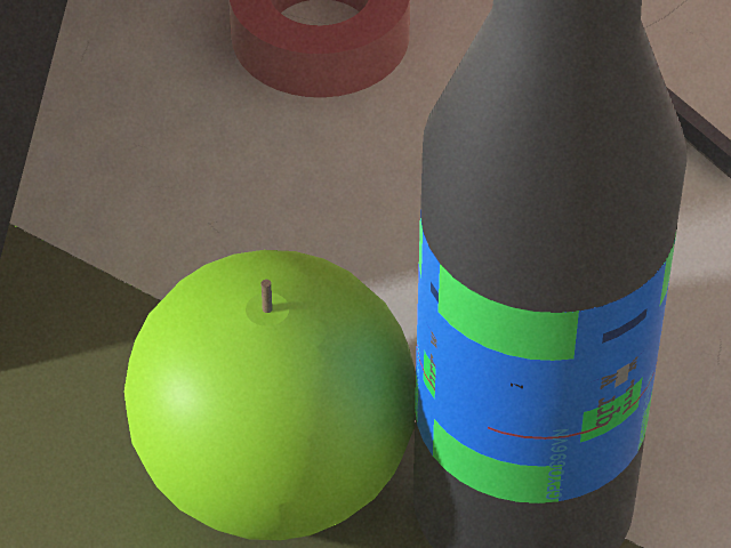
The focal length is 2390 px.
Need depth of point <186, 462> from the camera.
59.8 centimetres.
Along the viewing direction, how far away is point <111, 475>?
65.2 centimetres.
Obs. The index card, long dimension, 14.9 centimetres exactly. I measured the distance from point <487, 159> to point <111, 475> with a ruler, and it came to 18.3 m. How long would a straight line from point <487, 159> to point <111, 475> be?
18.3 m can't be right. It looks like about 18.3 centimetres.
